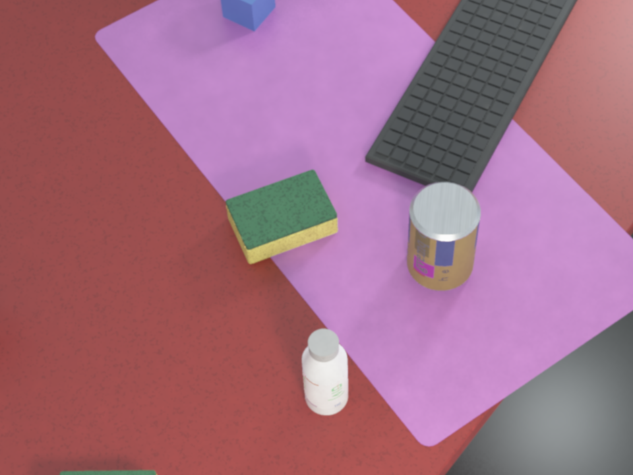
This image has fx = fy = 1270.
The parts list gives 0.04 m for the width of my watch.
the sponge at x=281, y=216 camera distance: 1.4 m
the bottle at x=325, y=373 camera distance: 1.24 m
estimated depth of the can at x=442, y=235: 1.29 m
